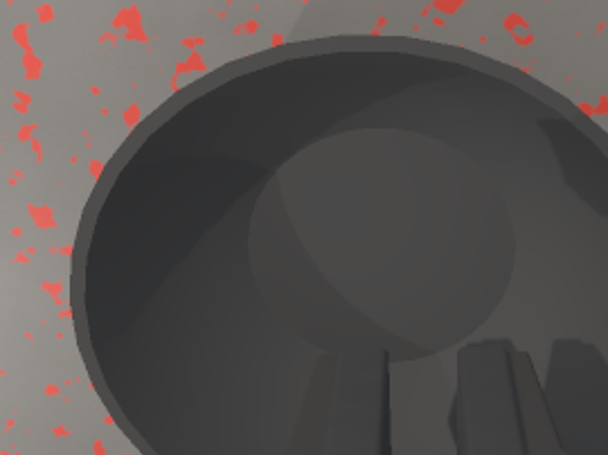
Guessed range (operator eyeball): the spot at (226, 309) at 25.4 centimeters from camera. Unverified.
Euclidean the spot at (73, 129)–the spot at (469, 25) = 9.6 centimeters
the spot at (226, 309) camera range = 18.3 centimeters
